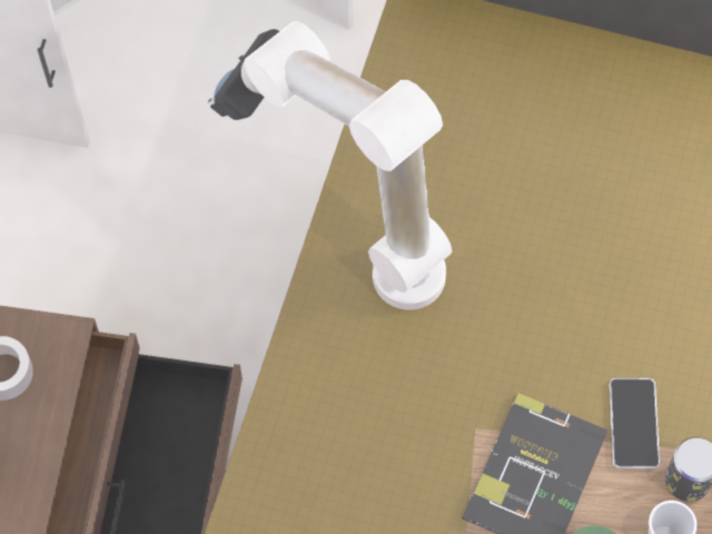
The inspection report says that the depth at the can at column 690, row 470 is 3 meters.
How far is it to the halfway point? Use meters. 1.5 meters.
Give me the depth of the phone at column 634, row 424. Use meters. 3.14 meters.
